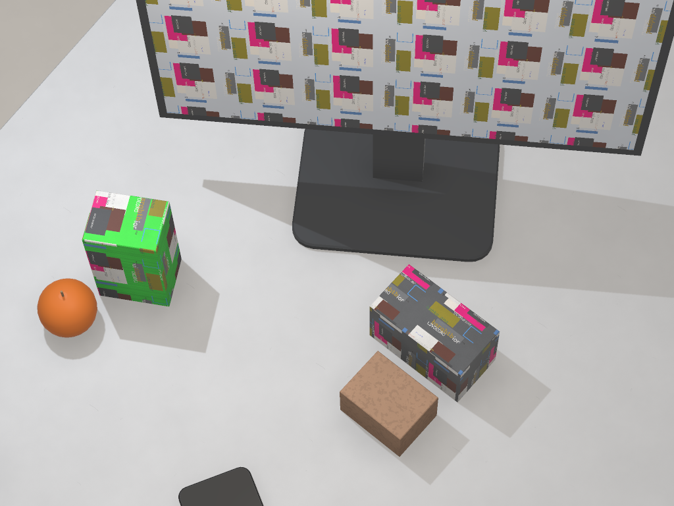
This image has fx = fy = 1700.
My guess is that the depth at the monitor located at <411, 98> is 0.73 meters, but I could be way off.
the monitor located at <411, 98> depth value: 1.71 meters
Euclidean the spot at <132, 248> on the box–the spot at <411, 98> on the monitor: 0.32 meters
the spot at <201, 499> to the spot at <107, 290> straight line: 0.26 meters
